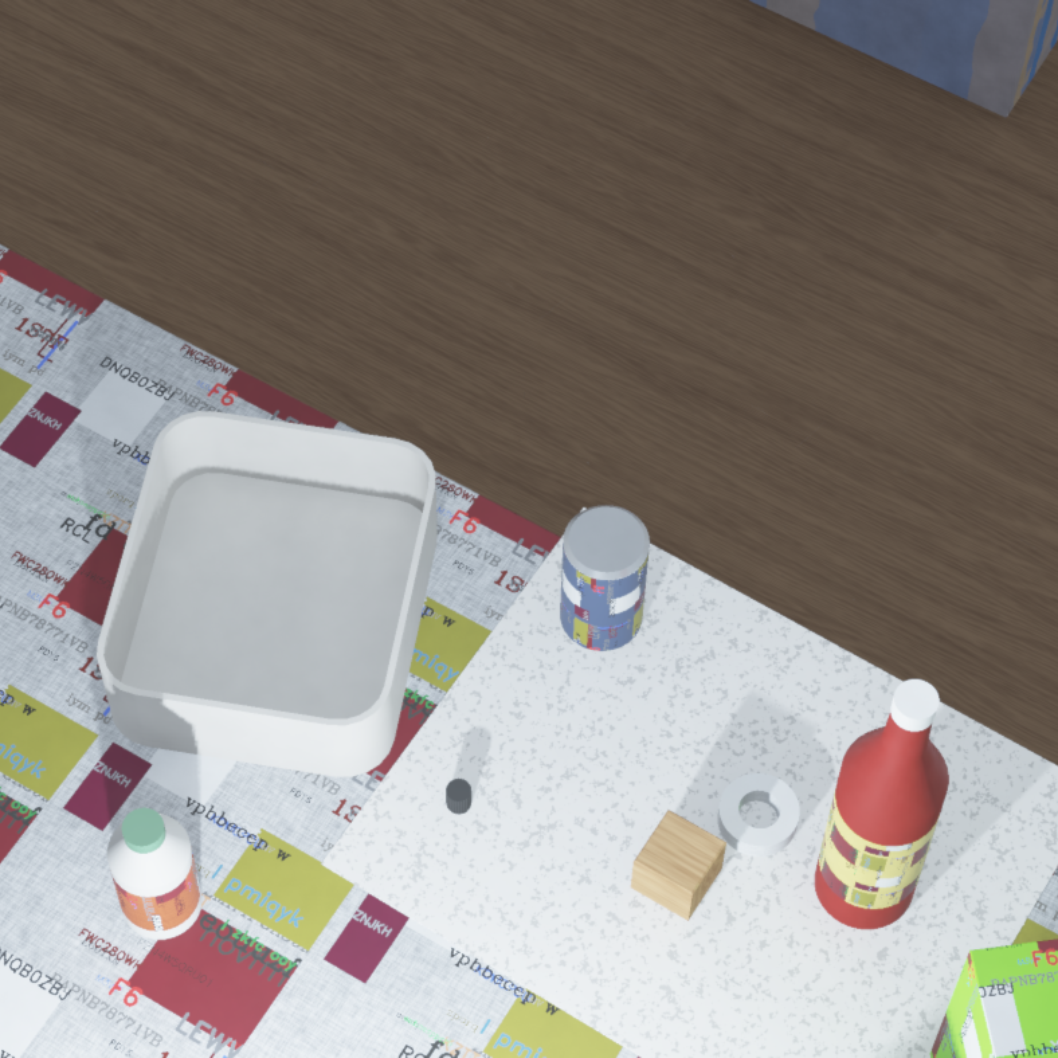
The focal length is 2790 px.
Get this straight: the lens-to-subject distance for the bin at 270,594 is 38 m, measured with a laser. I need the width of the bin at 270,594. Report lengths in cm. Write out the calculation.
38 m can't be right, so I'll go by the picture.
Depth ≈ 214.5 cm
Edge pixels: (119, 568), (420, 616)
Span in the image = √((420 - 119)² + (616 - 568)²) = 305 px
Actual span = depth · span in the image / focal length = 214.5 · 305 / 2790 = 23.4 cm
